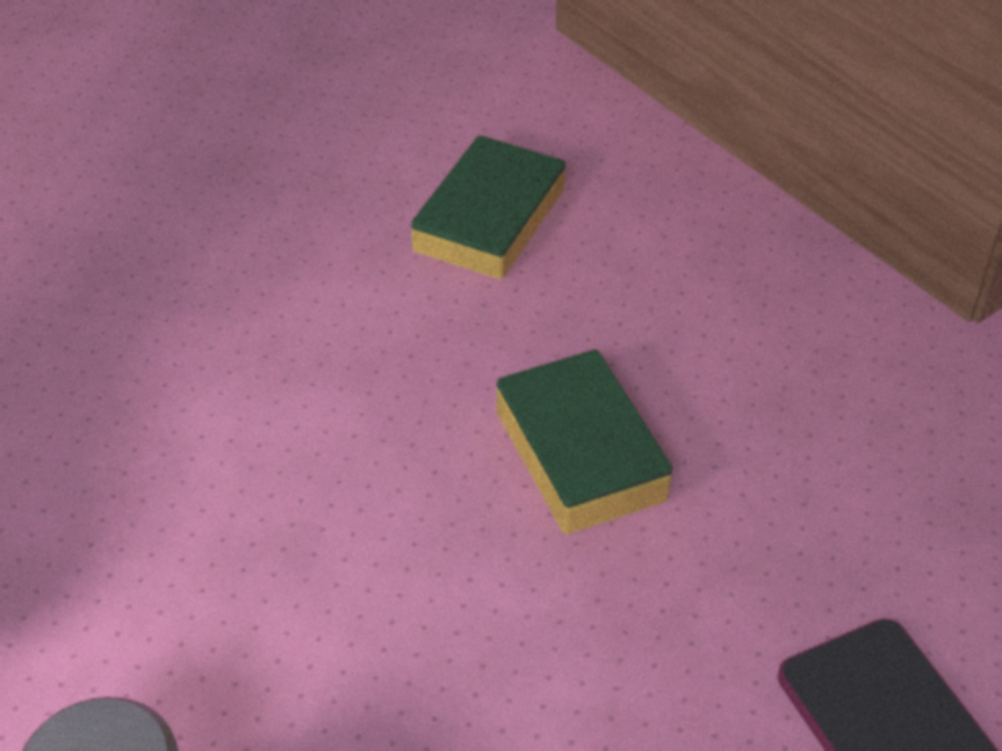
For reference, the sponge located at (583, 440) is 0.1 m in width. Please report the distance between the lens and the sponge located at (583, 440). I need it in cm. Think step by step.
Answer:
True size = 10.0 cm (given)
Endpoints: (528, 470), (636, 410)
Apparent size = sqrt((636 - 528)^2 + (470 - 410)^2) = 124 px
Focal length ≈ 1580 px
Depth = focal length * true size / apparent size = 1580 * 10.0 / 124 = 127.4 cm
